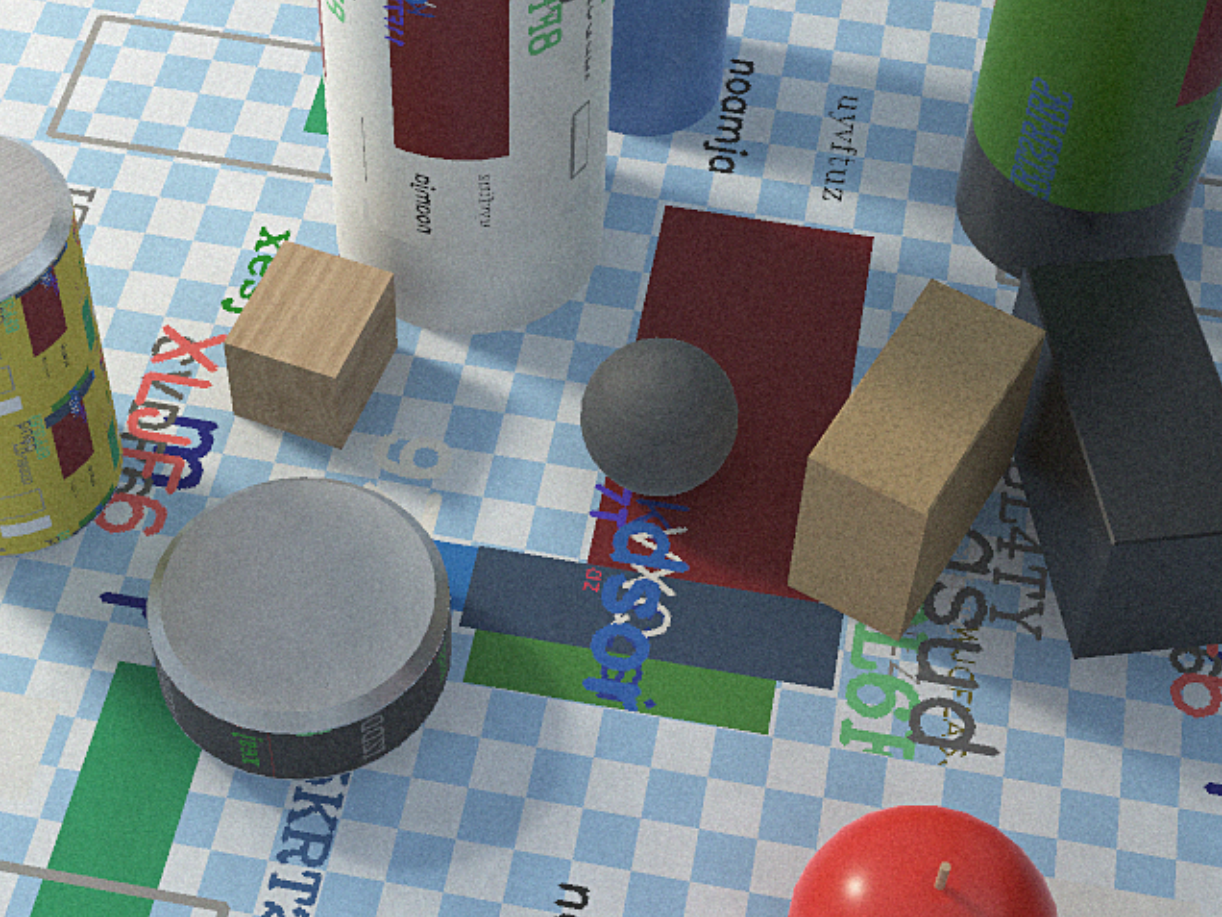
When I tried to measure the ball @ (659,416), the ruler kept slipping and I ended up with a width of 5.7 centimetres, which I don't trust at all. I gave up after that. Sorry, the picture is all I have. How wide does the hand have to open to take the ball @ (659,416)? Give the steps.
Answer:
Distance from the camera: about 74.0 cm
Edge pixels: (581, 417), (736, 417)
Apparent size = 736 - 581 = 155 px
Focal length: about 2510 px
Real size = distance from the camera * apparent size / focal length = 74.0 * 155 / 2510 = 4.6 cm
